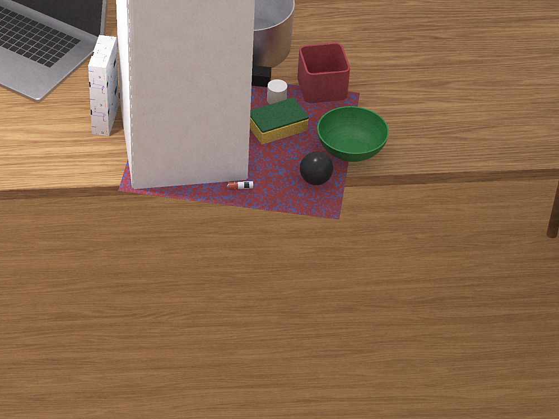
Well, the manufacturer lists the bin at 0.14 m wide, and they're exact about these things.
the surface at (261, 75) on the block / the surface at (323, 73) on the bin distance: 0.18 m.
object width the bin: 0.14 m.
